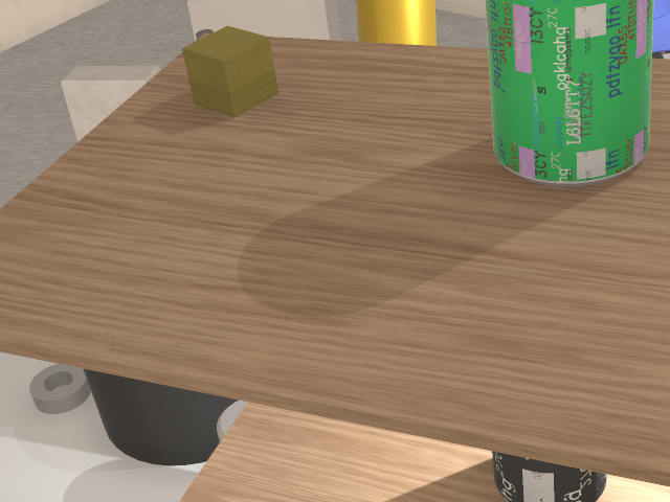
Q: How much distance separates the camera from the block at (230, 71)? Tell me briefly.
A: Somewhere near 55.2 cm.
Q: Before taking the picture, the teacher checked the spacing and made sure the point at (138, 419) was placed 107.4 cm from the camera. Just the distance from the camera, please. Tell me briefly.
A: That's given as 107.4 cm.
